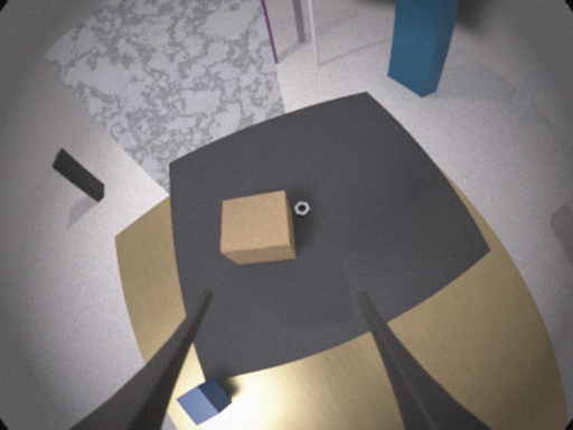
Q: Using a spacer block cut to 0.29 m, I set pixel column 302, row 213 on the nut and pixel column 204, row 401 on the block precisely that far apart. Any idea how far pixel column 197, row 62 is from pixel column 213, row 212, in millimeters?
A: Straight line: 546 millimetres.
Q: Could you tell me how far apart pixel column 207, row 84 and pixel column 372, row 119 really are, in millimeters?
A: Straight line: 563 millimetres.
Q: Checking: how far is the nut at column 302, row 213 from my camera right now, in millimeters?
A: 313 millimetres.
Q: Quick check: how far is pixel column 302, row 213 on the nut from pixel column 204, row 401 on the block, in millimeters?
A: 290 millimetres, going by the figure you gave.
